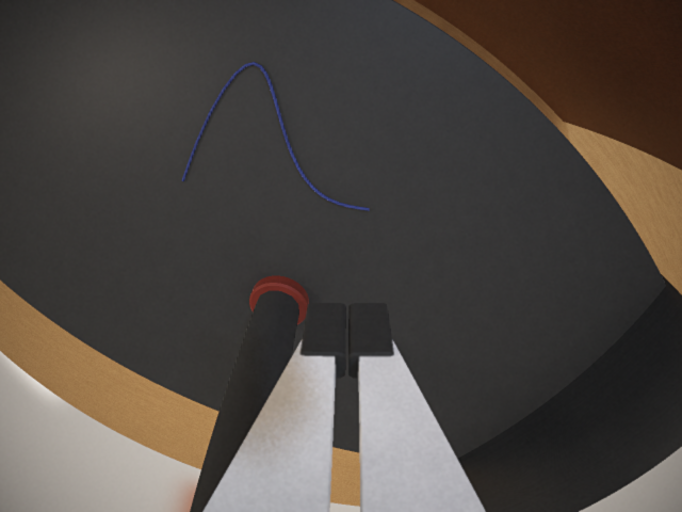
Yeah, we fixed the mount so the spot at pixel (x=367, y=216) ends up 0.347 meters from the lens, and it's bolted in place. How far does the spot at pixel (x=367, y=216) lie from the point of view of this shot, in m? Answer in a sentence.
The depth of the spot at pixel (x=367, y=216) is 0.347 meters.

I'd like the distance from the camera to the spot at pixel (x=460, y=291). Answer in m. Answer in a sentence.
The range from the camera to the spot at pixel (x=460, y=291) is 0.4 meters.

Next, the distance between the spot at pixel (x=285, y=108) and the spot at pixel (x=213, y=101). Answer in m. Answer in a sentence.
Measured in 3D, the distance from the spot at pixel (x=285, y=108) to the spot at pixel (x=213, y=101) is 0.079 meters.

